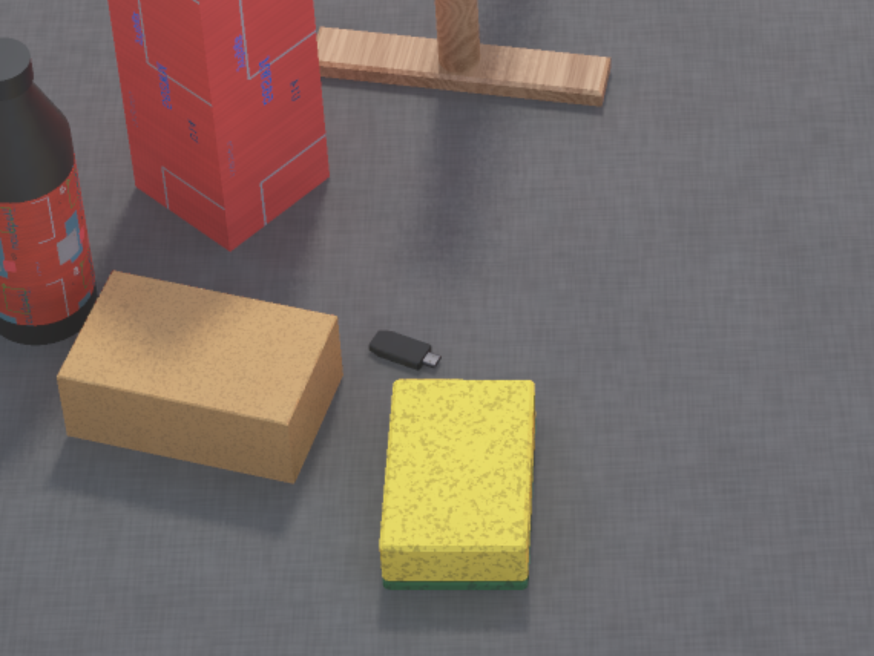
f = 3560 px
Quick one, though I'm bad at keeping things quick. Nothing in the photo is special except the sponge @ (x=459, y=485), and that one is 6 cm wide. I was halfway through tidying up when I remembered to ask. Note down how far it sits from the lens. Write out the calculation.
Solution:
True size ≈ 6.0 cm (as stated)
Edge pixels: (385, 481), (532, 488)
Size in pixels = √((532 − 385)² + (488 − 481)²) = 147 px
Distance from the camera = focal length × true size / size in pixels = 3560 × 6.0 / 147 = 145.3 cm
